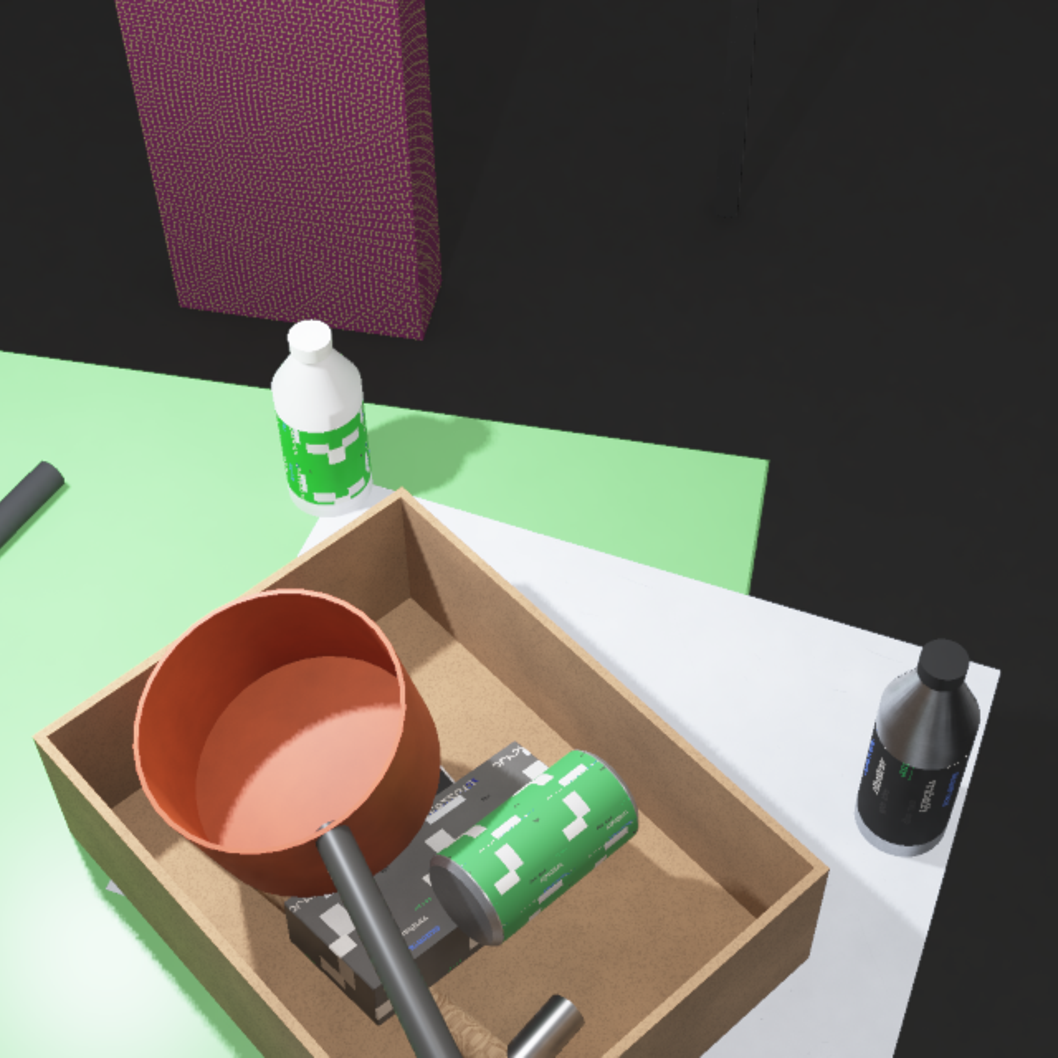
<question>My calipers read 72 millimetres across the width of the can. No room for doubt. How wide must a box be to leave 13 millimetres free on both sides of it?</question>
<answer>It works out to 98 millimetres.</answer>
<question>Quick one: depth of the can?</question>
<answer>It's 1290 millimetres away.</answer>
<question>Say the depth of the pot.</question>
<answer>That's 1391 millimetres.</answer>
